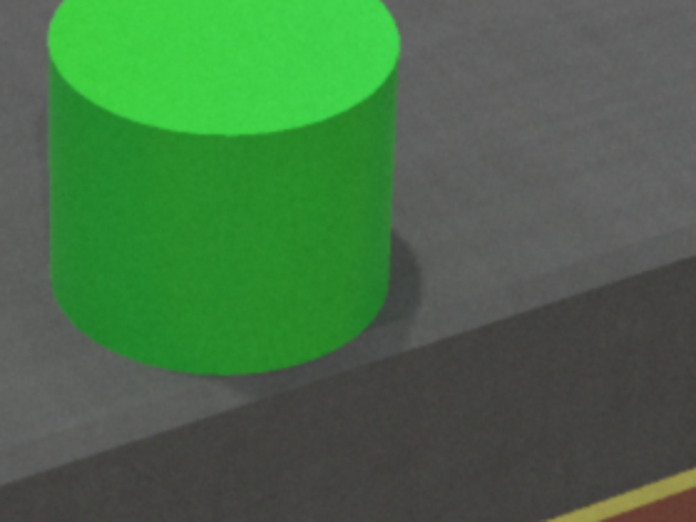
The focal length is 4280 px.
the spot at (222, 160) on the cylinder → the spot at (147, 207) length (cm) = 1
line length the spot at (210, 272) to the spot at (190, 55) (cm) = 2
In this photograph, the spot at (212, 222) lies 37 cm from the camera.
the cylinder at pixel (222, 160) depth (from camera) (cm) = 37
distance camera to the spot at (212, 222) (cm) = 37
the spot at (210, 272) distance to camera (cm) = 37
